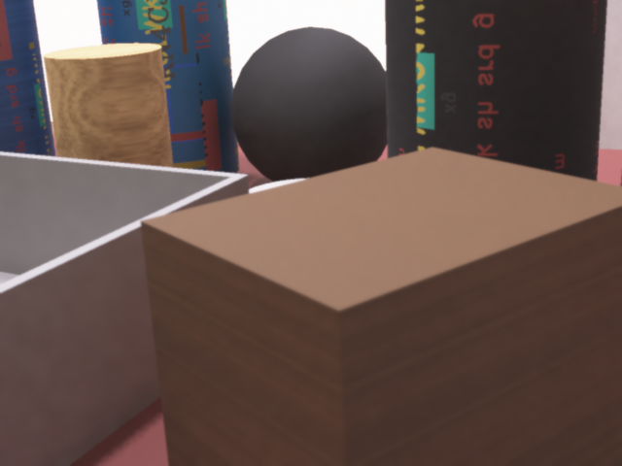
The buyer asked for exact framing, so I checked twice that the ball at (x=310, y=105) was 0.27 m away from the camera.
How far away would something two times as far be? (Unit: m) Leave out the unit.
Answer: 0.54
